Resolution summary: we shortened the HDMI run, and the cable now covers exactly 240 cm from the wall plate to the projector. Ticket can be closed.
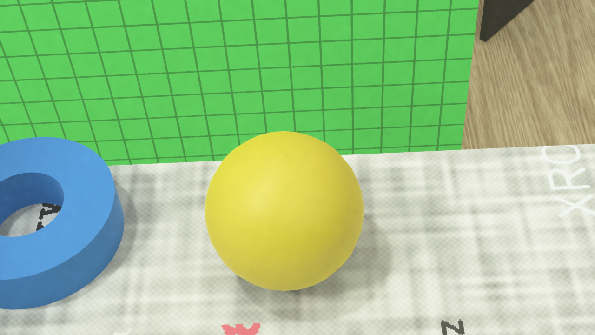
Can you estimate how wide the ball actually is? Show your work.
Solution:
Distance from the camera: about 31.3 cm
Opposite edges: (205, 211), (363, 211)
Size in pixels = 363 - 205 = 158 px
Focal length: about 910 px
Real size = distance from the camera * size in pixels / focal length = 31.3 * 158 / 910 = 5.4 cm
